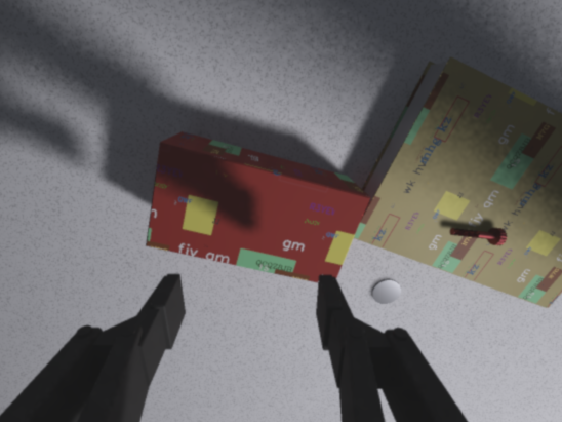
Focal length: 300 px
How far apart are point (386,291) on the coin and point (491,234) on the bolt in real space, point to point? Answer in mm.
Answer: 87
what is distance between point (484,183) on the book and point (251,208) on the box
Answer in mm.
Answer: 152
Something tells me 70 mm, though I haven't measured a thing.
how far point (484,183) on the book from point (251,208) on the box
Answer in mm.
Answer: 152
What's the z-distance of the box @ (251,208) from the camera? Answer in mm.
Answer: 165
